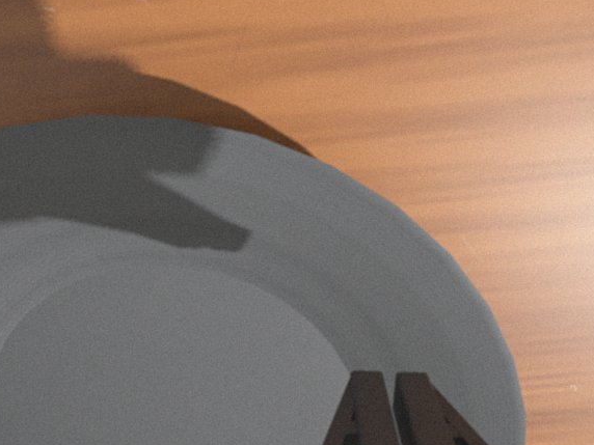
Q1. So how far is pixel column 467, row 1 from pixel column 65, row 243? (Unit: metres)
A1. 0.115

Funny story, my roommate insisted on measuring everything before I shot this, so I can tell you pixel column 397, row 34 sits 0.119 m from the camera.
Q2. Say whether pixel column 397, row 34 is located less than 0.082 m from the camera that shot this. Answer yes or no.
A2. No.

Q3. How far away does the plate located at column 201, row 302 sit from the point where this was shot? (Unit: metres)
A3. 0.141

